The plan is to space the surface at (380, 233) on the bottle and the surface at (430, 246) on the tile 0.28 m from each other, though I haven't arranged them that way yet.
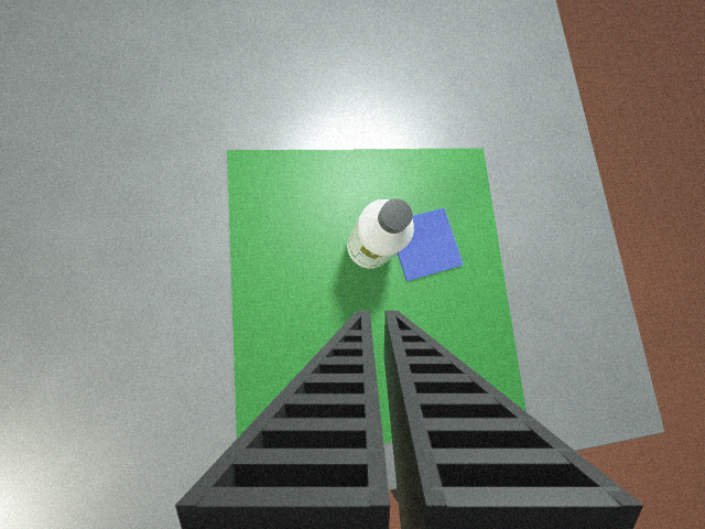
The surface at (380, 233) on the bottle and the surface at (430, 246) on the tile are 0.134 m apart.
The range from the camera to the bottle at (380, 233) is 0.354 m.
